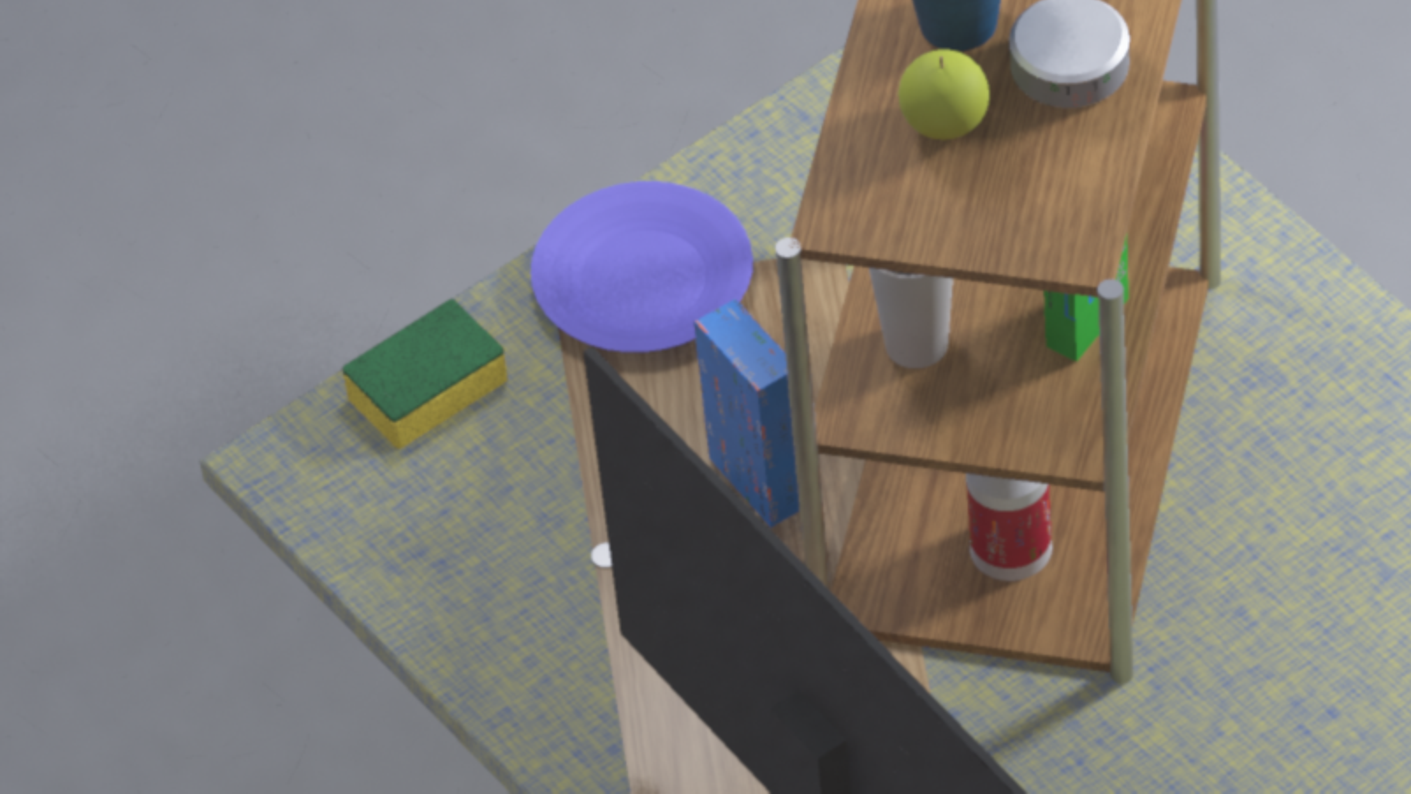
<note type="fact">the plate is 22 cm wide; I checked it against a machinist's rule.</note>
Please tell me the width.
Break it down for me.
True size = 22.0 cm (from the question)
No estimate is needed, so the answer is 22.0 cm.
